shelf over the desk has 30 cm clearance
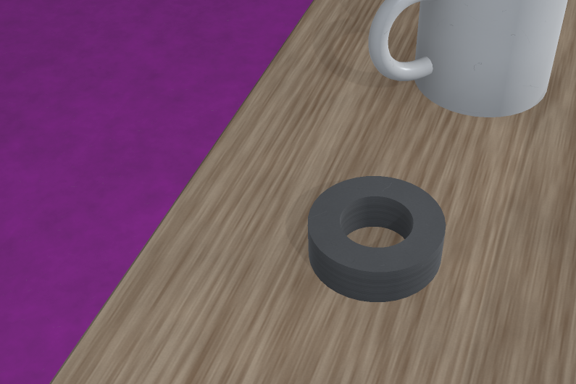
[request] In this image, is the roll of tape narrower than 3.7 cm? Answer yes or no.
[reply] no
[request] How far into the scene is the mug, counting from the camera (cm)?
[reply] 38.8 cm
